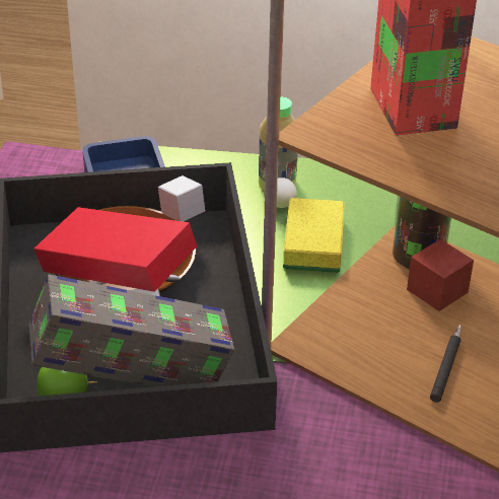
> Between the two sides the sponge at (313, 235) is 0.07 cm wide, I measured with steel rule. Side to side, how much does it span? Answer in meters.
About 0.07m, going by the photo. Is 0.07 cm a typo?
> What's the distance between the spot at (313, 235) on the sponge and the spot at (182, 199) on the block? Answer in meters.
around 0.17m
